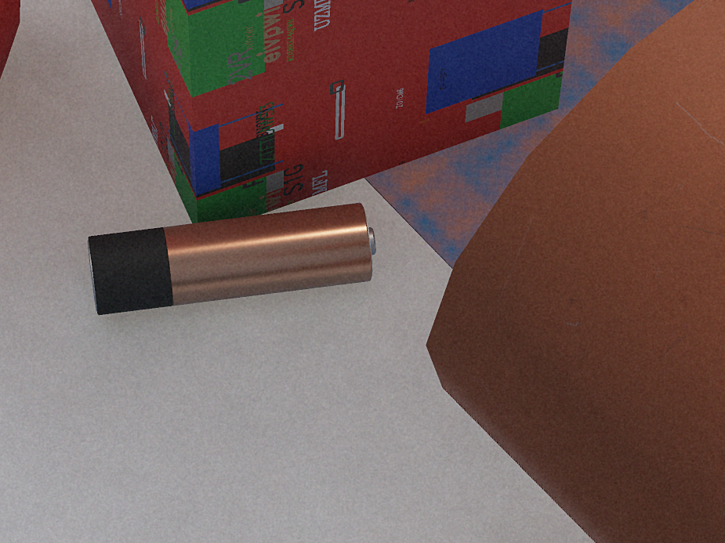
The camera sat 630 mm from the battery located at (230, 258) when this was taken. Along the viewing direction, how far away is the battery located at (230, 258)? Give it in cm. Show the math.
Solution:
Depth = 63.0 cm (as stated)
There's nothing to calculate: the depth is 63.0 cm.
